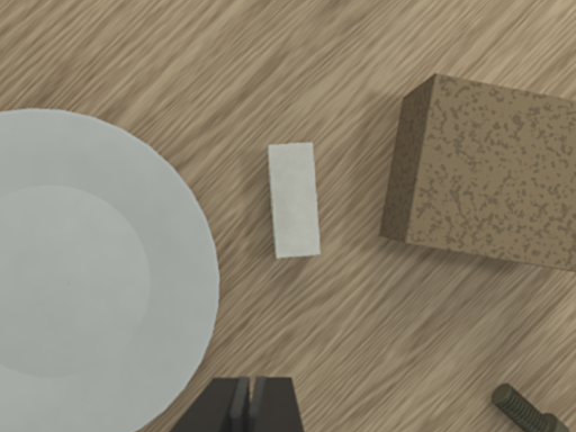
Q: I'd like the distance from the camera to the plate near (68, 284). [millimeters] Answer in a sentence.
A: The distance between the lens and the plate near (68, 284) is 425 millimetres.
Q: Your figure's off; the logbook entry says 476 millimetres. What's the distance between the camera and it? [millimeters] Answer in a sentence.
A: The camera is separated from the plate near (68, 284) by 476 millimetres.
